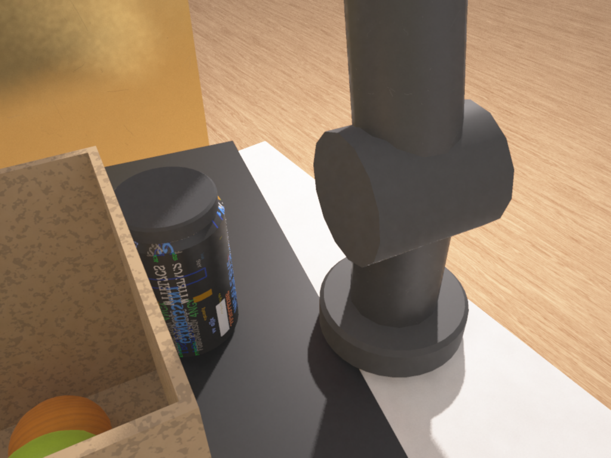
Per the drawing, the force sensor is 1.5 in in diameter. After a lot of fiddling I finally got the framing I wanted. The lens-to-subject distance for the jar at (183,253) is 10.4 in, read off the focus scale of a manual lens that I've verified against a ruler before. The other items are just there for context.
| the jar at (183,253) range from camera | 10.4 in |
